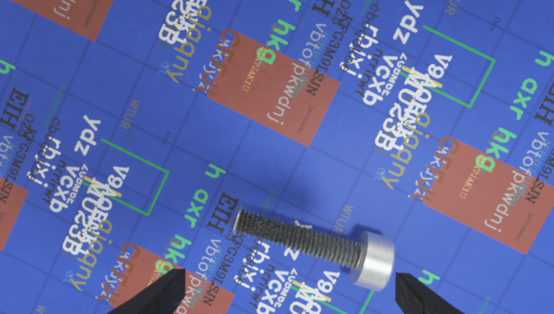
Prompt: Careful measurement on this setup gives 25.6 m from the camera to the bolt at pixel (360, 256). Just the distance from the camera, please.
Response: That 25.6 m doesn't fit this picture. I'd estimate 25.6 cm.

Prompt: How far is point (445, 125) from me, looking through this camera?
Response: That's 27.5 cm.

